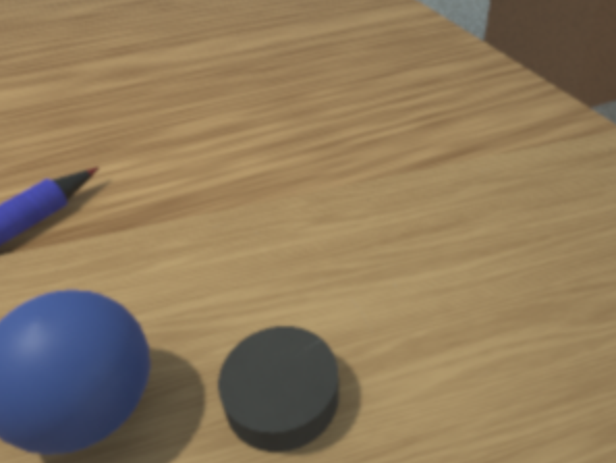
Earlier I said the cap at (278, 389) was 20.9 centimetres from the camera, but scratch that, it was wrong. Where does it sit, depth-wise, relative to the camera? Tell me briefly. The range from the camera to the cap at (278, 389) is 20.6 centimetres.
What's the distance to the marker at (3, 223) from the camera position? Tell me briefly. The camera sees the marker at (3, 223) at a depth of 29.2 centimetres.
